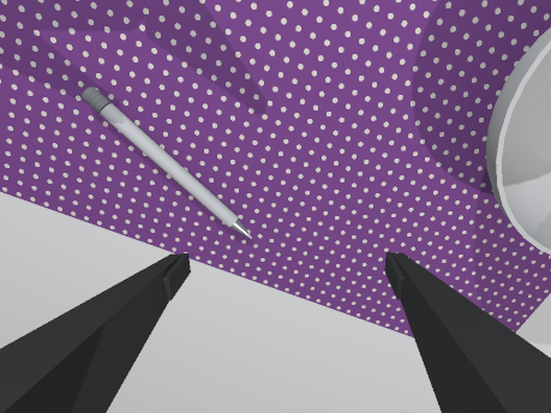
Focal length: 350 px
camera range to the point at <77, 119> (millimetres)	259
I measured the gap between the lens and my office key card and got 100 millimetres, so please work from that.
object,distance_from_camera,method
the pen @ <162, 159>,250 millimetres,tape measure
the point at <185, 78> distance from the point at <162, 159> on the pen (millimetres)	56
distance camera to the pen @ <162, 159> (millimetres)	250
